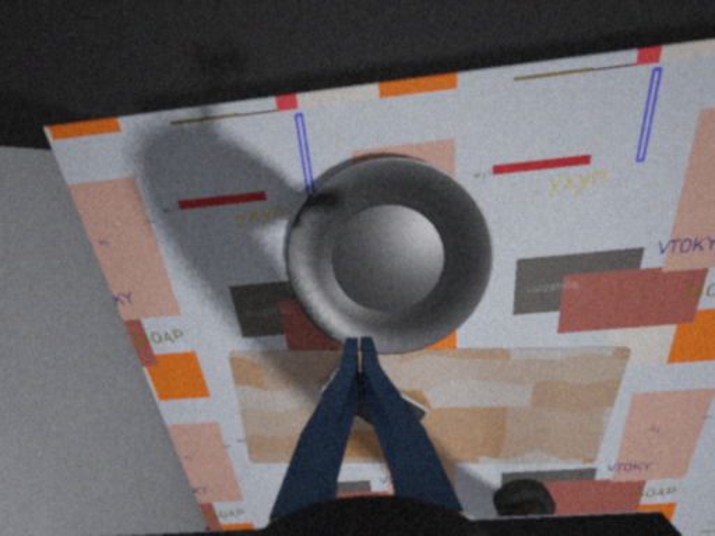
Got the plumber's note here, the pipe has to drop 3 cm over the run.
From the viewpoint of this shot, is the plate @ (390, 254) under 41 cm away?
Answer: Yes.
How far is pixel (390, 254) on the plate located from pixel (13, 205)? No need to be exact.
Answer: 57 cm.
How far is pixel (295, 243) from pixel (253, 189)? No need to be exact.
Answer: 8 cm.
